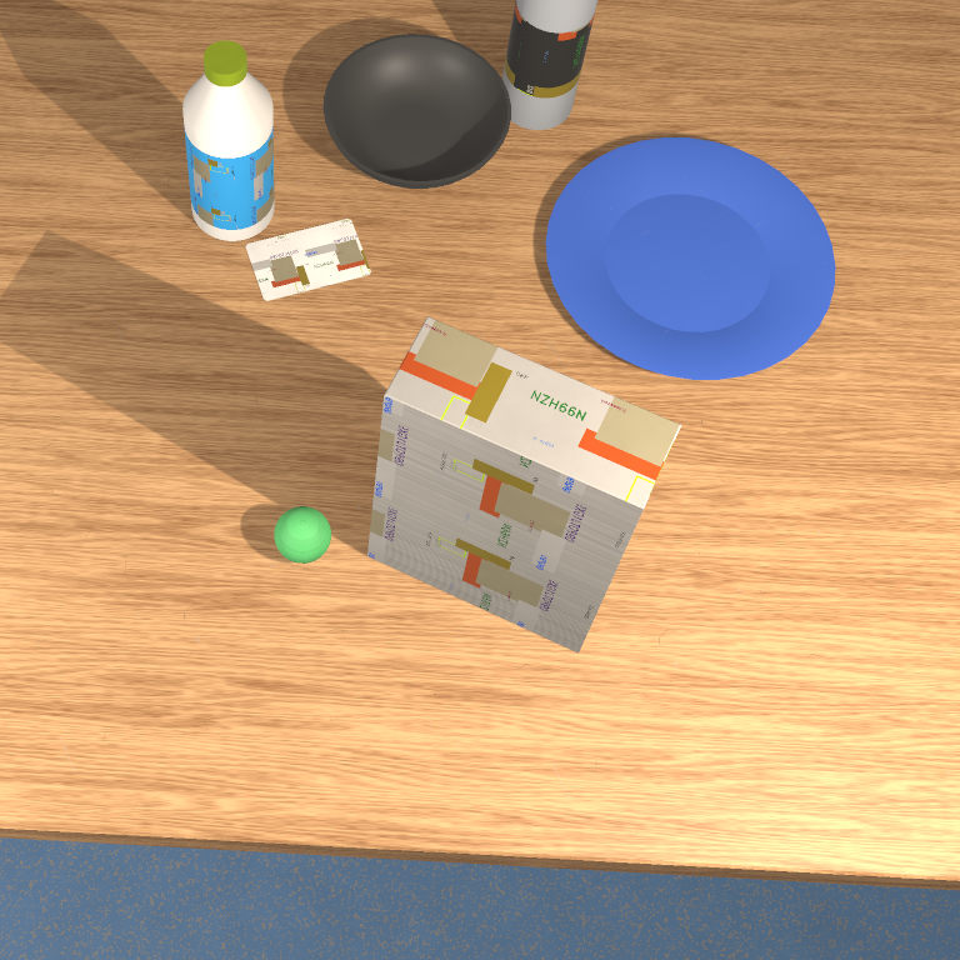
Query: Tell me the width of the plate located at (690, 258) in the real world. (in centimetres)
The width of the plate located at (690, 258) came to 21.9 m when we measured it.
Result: It looks closer to 21.9 cm, so I'd double-check that 21.9 m.
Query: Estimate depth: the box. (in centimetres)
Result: 98.1 cm
